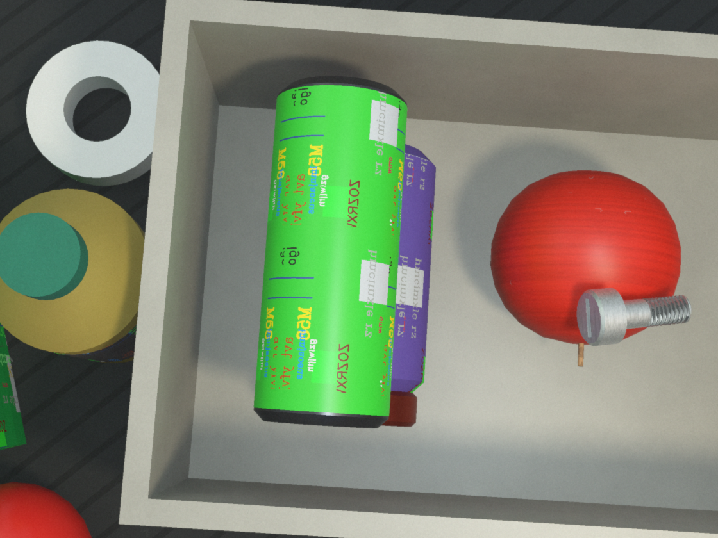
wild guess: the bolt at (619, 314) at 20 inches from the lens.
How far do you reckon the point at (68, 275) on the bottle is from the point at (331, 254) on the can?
Roughly 3.8 inches.
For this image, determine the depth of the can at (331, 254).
I'd say 15.9 inches.
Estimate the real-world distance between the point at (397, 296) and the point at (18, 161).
Roughly 8.1 inches in a straight line.
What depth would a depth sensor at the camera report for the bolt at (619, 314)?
The bolt at (619, 314) sits about 16.7 inches away.
